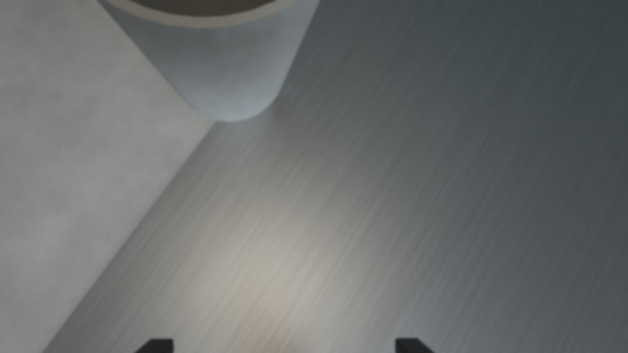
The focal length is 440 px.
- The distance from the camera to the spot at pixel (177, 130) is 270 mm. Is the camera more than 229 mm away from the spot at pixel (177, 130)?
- yes
